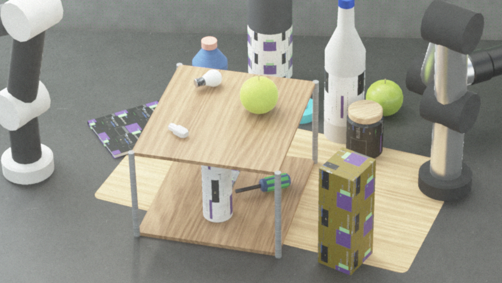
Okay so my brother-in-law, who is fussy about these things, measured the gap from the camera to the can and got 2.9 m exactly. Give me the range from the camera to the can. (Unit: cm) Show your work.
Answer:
Depth ~ 290.0 cm (as stated)
Answer: 290.0 cm
